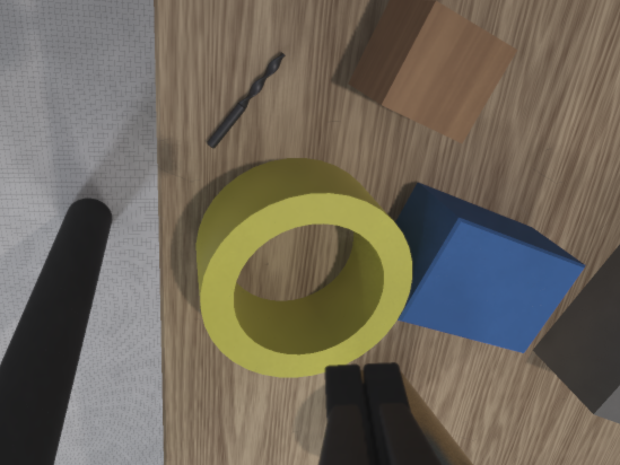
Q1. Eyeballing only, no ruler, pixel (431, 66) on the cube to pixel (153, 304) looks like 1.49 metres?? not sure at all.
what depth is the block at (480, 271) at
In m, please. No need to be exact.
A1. ~0.27 metres

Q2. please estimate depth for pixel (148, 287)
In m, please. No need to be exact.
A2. ~1.15 metres

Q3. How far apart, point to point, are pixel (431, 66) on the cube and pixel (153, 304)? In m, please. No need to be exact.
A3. ~1.08 metres

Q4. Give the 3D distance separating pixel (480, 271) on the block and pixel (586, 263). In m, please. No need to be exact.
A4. ~0.14 metres

